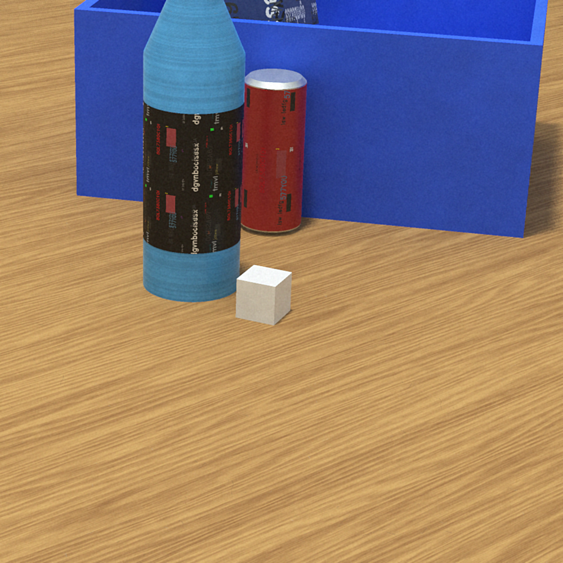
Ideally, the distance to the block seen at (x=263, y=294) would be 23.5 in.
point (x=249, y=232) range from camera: 53.7 in.
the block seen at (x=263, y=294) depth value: 46.4 in.
